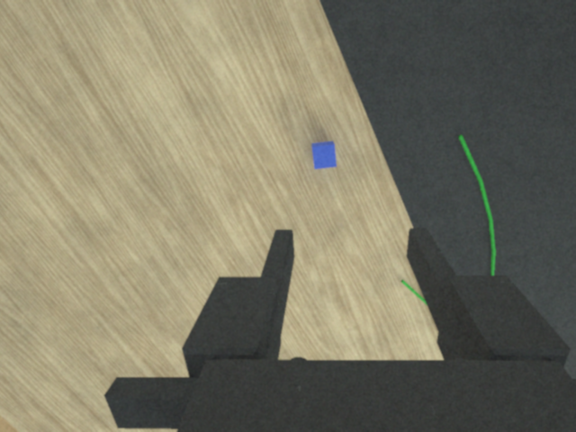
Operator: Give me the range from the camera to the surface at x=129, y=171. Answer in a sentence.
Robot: Its depth is about 395 millimetres.
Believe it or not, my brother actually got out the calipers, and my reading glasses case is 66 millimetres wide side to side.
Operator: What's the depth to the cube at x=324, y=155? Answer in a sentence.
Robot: It's roughly 349 millimetres from the lens.
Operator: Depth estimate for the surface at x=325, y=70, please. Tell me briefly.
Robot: Around 340 millimetres.
